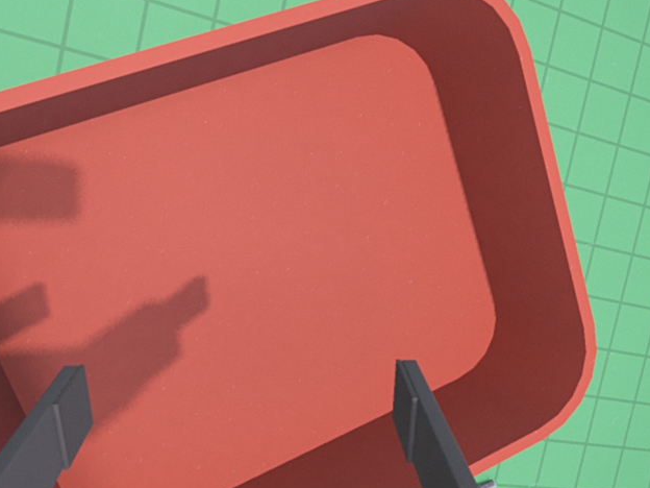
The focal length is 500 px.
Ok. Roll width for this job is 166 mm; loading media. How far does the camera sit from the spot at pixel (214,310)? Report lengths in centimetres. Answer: Around 28.9 cm
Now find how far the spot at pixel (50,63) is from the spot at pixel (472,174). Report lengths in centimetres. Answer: Around 25.3 cm
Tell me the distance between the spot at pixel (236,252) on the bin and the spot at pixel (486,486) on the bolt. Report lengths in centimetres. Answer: Around 24.6 cm
